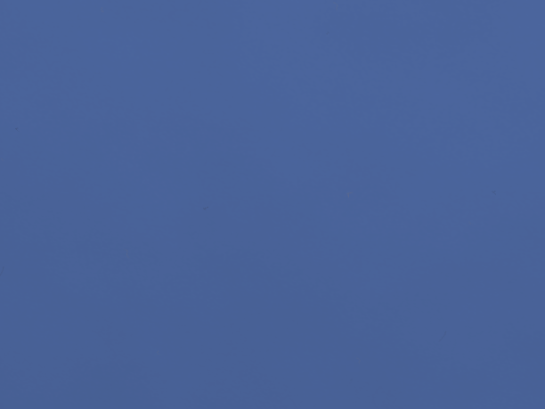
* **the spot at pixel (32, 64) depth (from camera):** 38.5 centimeters.
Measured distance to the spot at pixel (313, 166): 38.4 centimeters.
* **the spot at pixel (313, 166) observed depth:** 38.4 centimeters.
